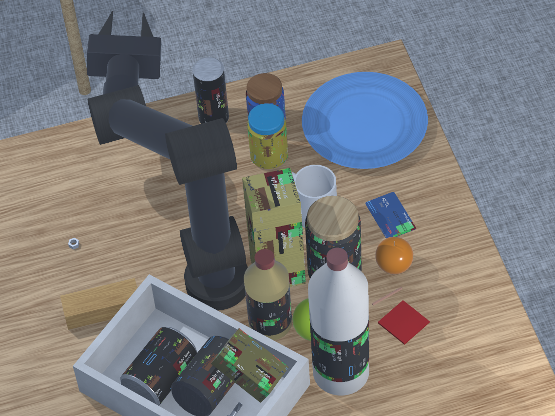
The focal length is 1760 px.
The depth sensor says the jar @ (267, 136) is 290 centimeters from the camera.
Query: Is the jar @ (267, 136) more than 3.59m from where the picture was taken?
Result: No
